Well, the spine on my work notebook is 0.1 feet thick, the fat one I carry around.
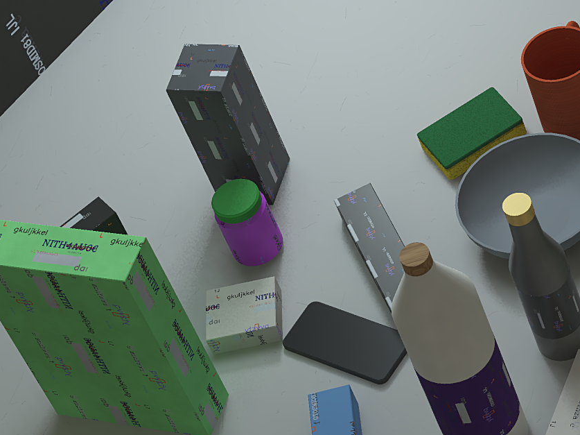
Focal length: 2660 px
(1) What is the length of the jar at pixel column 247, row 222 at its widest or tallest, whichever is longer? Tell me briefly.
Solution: About 0.3 feet.
